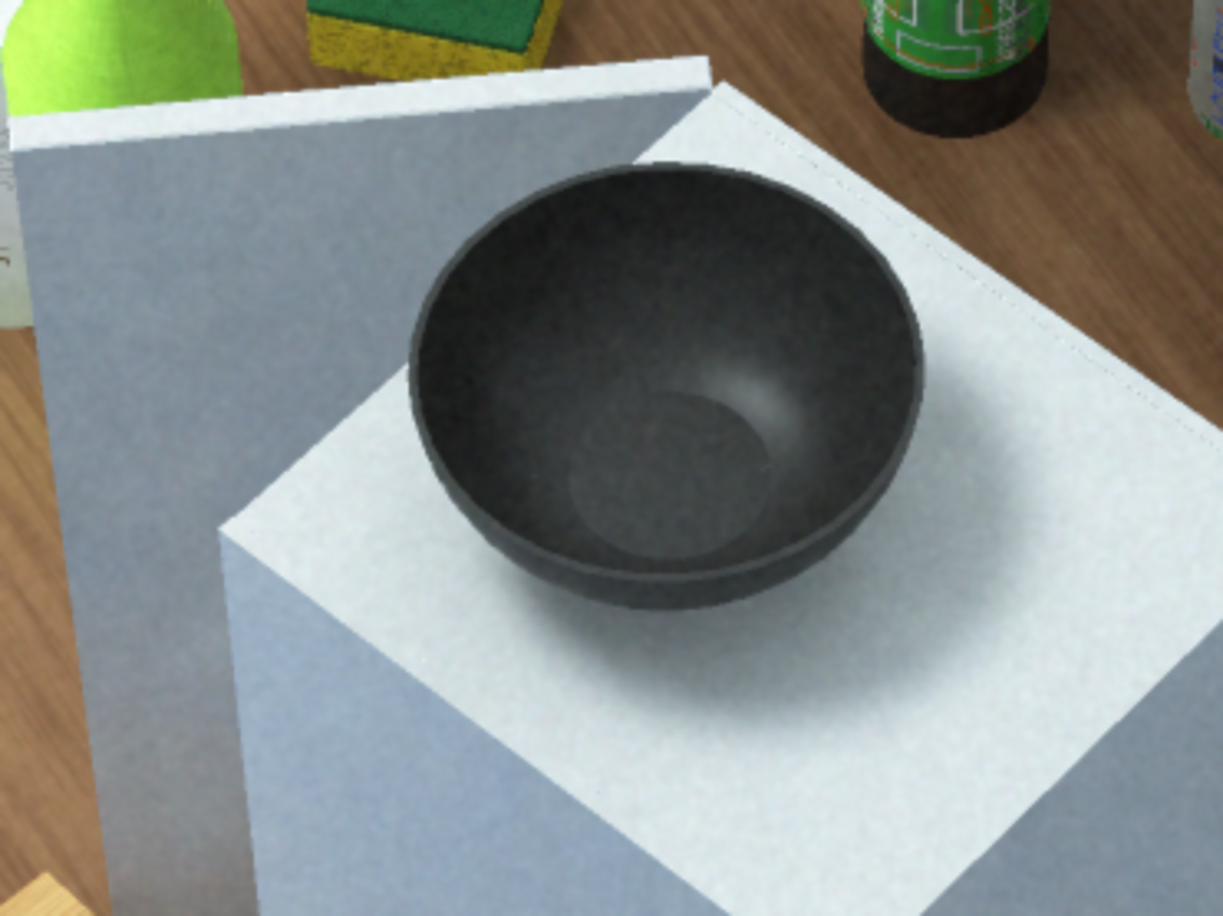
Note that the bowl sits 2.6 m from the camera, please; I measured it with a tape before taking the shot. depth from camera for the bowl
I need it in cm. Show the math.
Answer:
Depth ≈ 260.0 cm (your figure)
Answer: 260.0 cm
